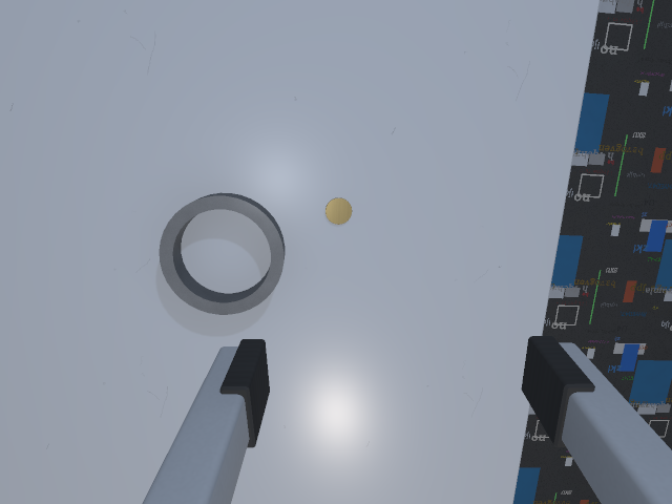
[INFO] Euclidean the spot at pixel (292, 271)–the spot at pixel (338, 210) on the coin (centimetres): 6.6
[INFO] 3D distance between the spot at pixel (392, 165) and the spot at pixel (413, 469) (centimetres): 29.8
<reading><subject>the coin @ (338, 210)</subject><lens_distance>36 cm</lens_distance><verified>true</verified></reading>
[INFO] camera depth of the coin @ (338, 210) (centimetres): 36
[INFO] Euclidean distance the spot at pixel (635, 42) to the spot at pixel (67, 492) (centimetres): 143.2
